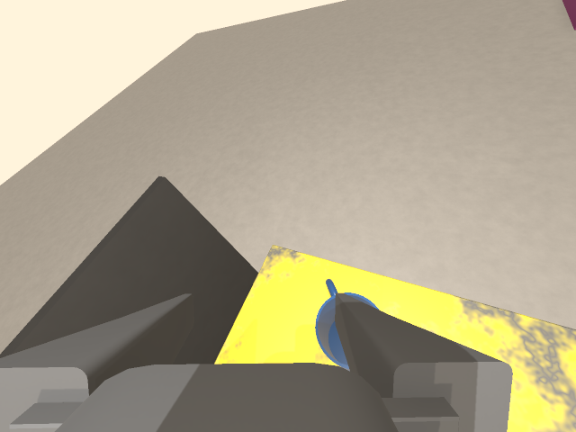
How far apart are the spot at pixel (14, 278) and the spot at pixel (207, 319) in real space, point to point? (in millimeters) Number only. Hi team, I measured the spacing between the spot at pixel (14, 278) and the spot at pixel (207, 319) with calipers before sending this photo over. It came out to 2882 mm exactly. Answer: 2882
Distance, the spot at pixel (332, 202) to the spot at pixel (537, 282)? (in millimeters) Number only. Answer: 1210
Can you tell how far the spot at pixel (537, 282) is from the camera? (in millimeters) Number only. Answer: 1168
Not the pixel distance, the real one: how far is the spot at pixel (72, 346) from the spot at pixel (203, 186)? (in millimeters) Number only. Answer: 2423
